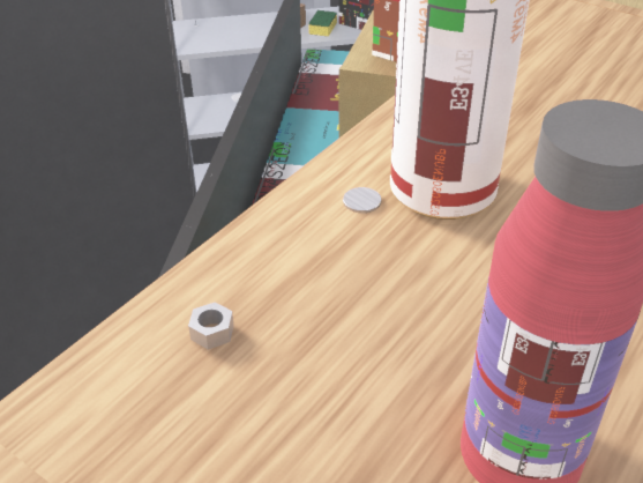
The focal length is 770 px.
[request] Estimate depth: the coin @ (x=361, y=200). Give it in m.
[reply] Its depth is about 0.38 metres.
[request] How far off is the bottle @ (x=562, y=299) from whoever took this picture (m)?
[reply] That's 0.197 metres.
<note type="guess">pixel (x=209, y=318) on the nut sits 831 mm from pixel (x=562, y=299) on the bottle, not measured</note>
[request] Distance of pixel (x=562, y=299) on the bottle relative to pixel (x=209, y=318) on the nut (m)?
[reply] Close to 0.163 metres.
